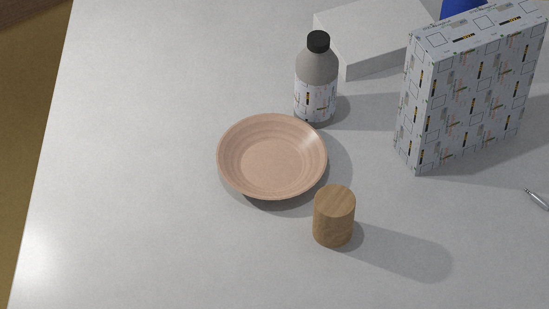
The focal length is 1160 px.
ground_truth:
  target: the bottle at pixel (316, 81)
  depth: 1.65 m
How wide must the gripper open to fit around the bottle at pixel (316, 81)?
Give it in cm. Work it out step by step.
Depth: about 165.0 cm (as stated)
Opposite edges: (295, 78), (337, 80)
Apparent span = sqrt((337 - 295)^2 + (80 - 78)^2) = 42 px
Physical span = depth * apparent span / focal length = 165.0 * 42 / 1160 = 6.0 cm
